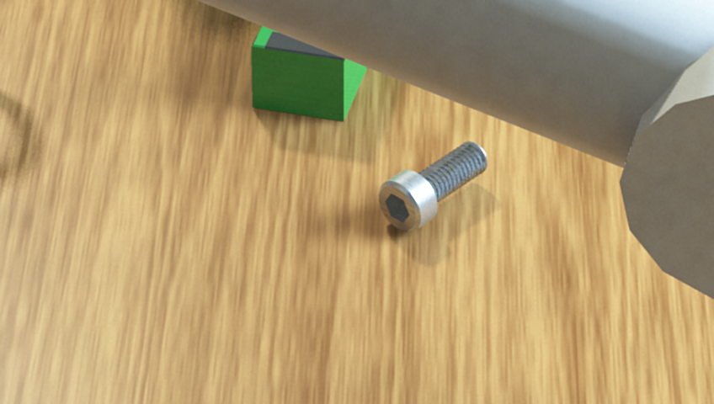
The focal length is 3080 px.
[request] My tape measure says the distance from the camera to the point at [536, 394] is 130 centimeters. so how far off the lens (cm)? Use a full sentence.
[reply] Along the camera's viewing axis, the point at [536, 394] is 130 cm out.
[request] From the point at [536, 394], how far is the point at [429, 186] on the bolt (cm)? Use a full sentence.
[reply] The direct distance between the point at [429, 186] on the bolt and the point at [536, 394] works out to 12.5 cm.
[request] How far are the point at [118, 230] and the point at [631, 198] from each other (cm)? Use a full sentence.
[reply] The vector from the point at [118, 230] to the point at [631, 198] has a length of 41.4 cm.
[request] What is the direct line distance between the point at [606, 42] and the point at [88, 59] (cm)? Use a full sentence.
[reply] The segment joining the point at [606, 42] and the point at [88, 59] has a length of 52.6 cm.
